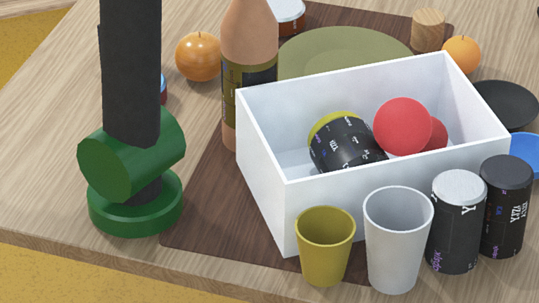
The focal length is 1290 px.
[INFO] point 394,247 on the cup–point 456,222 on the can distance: 0.3 ft
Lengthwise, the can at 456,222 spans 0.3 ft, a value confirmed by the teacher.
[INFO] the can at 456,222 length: 0.3 ft
